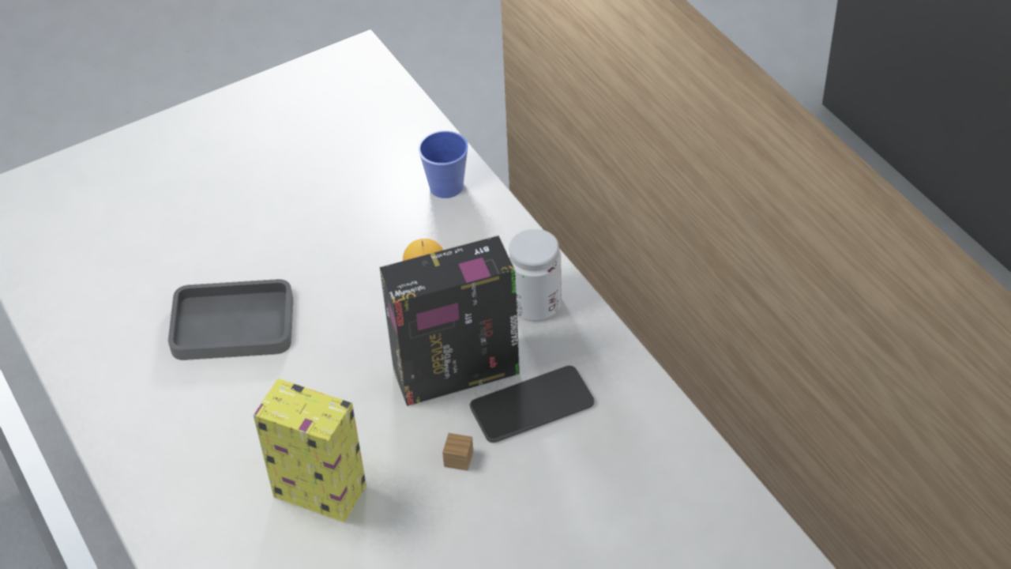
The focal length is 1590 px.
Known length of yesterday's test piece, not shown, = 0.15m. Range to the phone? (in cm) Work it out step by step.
Physical size ≈ 15.0 cm
Edges: (478, 423), (584, 384)
Size in pixels = √((584 - 478)² + (423 - 384)²) = 113 px
Distance from the camera = focal length · physical size / size in pixels = 1590 · 15.0 / 113 = 211.1 cm
